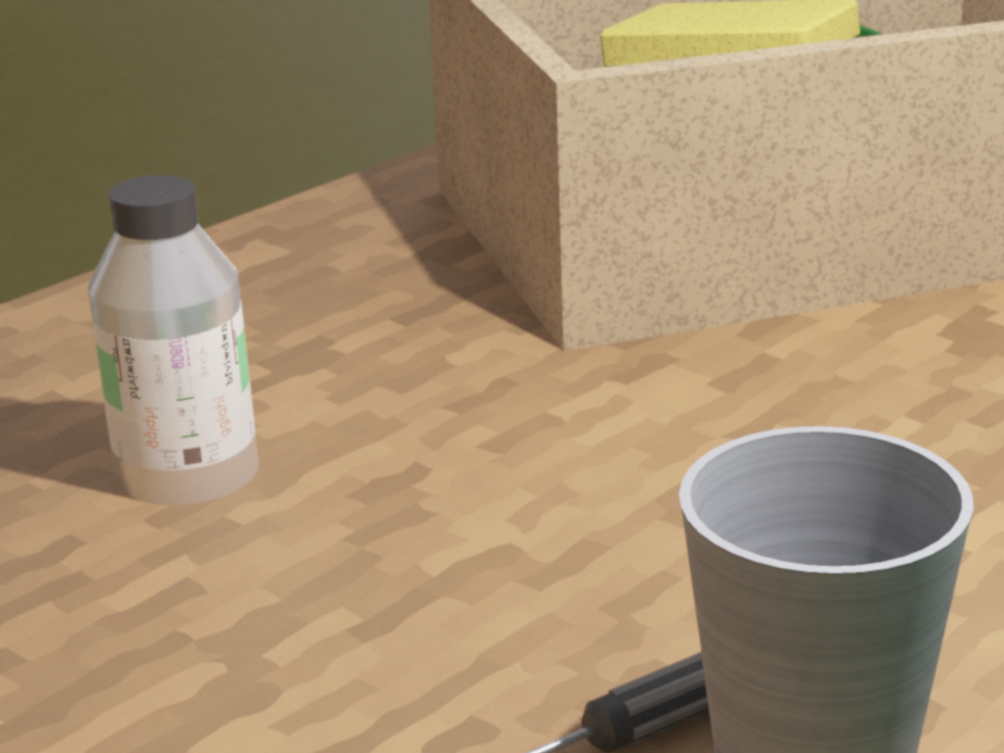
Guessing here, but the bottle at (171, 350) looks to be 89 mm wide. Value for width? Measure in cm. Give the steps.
Depth ≈ 75.9 cm
Endpoints: (97, 349), (243, 329)
Apparent span = √((243 − 97)² + (349 − 329)²) = 147 px
Focal length ≈ 2080 px
True span = depth × apparent span ÷ focal length = 75.9 × 147 ÷ 2080 = 5.4 cm
